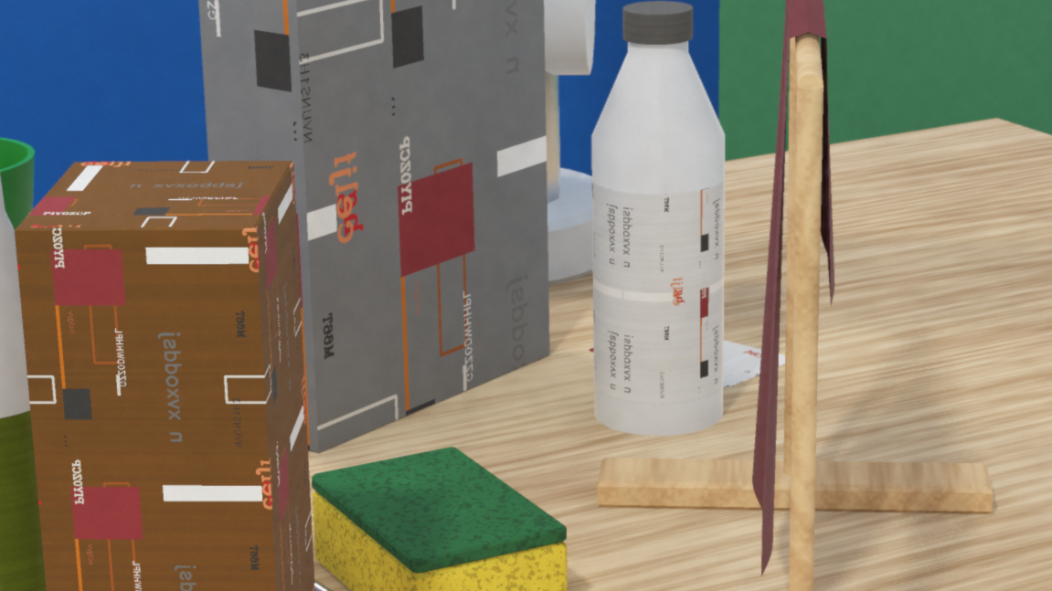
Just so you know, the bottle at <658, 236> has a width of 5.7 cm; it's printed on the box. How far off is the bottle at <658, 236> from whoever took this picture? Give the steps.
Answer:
Physical span = 5.7 cm (your figure)
Endpoints: (592, 218), (724, 218)
Span in the image = 724 − 592 = 132 px
Focal length ≈ 2550 px
Distance from the camera = focal length × physical span / span in the image = 2550 × 5.7 / 132 = 110.1 cm
